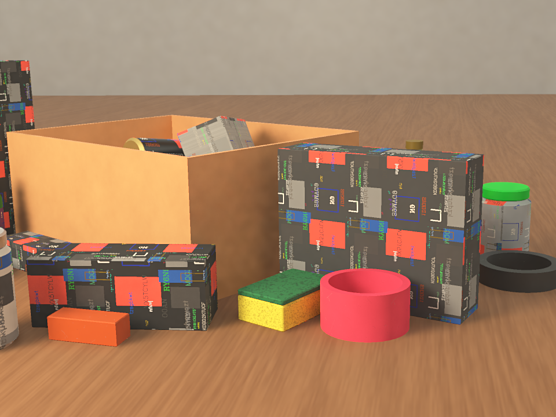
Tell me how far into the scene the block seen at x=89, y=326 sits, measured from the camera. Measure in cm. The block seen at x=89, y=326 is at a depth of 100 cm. 100 cm
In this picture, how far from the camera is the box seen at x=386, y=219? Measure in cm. 107.8 cm
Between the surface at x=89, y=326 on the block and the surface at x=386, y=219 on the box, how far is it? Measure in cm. 42.7 cm
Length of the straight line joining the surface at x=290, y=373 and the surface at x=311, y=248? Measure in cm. 28.3 cm
